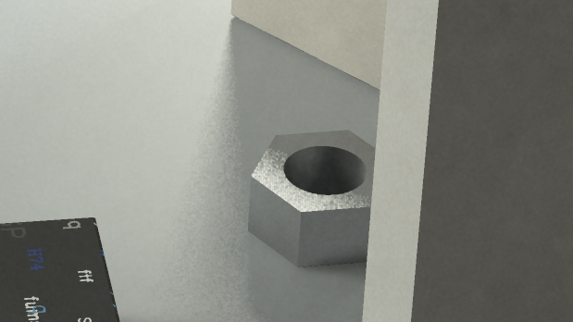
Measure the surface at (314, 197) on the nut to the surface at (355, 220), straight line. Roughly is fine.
1 cm

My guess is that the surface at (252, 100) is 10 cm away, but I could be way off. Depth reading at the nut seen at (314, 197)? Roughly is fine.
99 cm

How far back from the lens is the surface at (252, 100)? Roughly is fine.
105 cm

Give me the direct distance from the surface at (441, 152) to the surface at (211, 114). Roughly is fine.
42 cm

